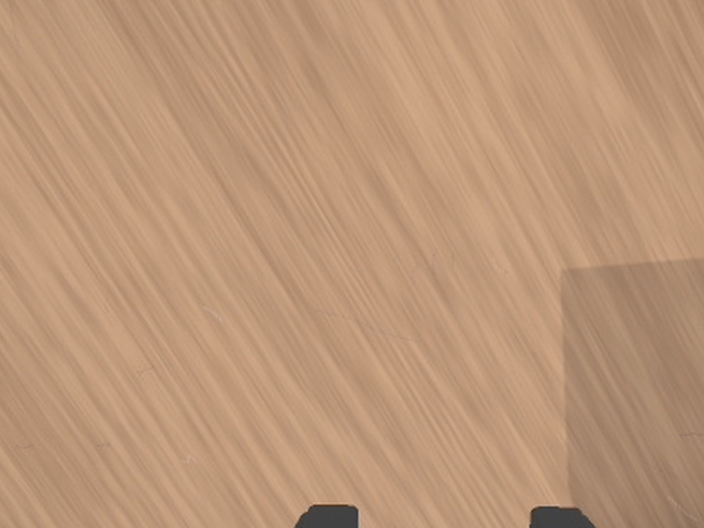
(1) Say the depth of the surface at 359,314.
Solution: 173 millimetres.
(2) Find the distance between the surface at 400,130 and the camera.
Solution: 169 millimetres.
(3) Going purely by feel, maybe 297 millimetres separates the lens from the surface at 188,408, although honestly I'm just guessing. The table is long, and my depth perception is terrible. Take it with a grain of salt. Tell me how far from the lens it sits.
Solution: 177 millimetres.
